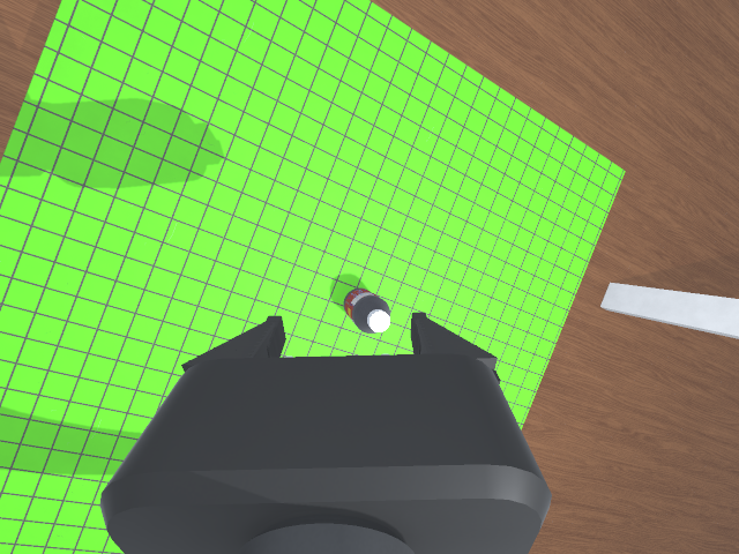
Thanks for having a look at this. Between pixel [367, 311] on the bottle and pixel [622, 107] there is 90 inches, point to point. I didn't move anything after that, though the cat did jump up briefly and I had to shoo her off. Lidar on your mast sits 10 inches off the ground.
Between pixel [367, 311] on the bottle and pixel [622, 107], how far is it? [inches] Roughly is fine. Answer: From what you told me, 90 inches.
